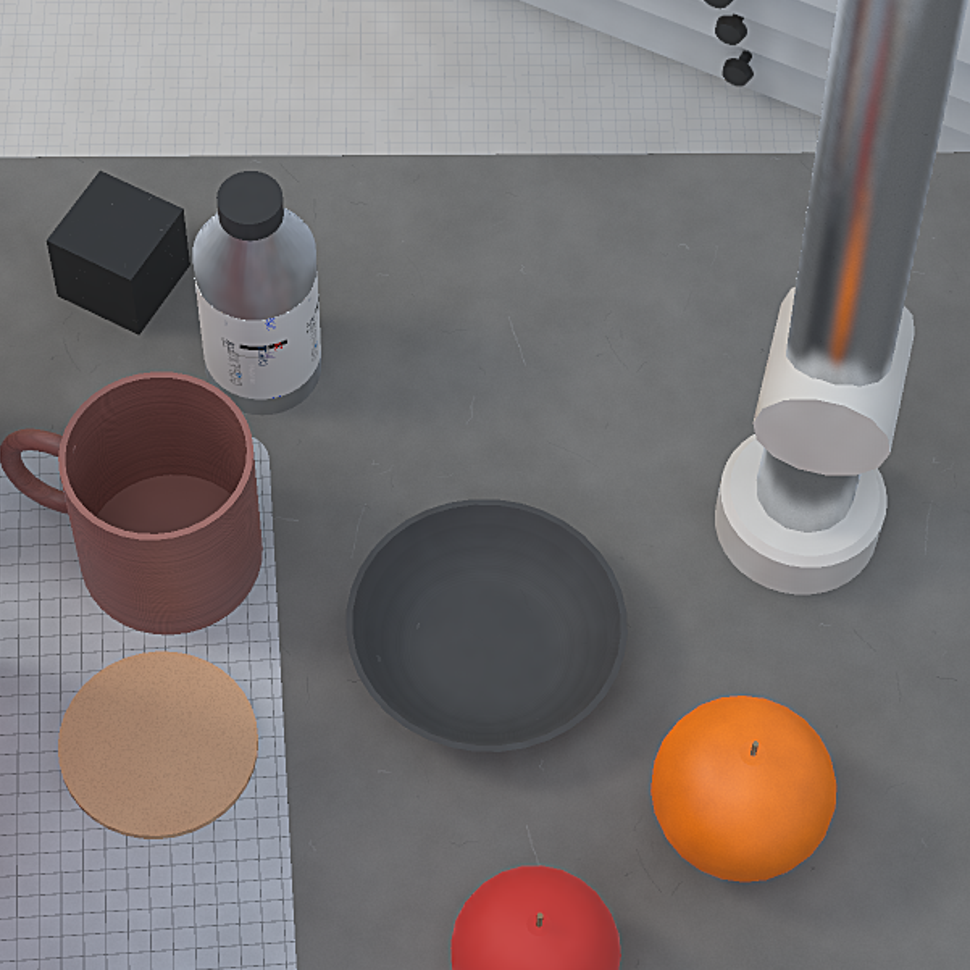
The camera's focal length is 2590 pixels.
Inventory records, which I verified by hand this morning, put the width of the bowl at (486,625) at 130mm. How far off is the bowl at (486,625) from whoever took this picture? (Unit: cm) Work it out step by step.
Physical size ≈ 13.0 cm (as stated)
Edge pixels: (346, 625), (627, 625)
Size in pixels = 627 - 346 = 281 px
Distance from the camera = focal length · physical size / size in pixels = 2590 · 13.0 / 281 = 119.8 cm
